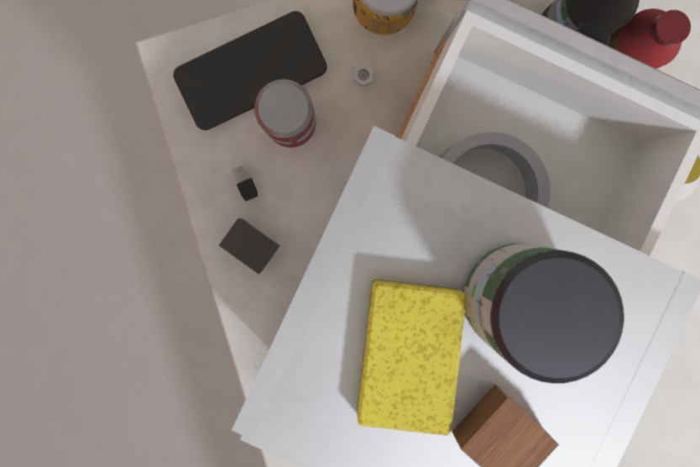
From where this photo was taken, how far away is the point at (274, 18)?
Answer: 0.916 metres
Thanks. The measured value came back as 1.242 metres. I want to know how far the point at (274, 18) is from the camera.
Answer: 1.242 metres
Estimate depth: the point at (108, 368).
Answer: 2.432 metres
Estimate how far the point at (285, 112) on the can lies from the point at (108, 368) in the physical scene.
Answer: 1.581 metres
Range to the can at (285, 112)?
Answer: 1.065 metres
